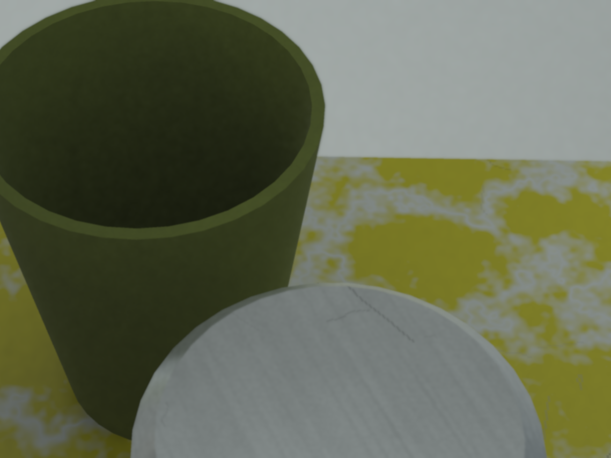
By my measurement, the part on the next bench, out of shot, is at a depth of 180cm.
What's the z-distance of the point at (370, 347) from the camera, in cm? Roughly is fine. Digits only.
22
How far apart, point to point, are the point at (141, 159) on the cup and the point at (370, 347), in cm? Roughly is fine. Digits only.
15
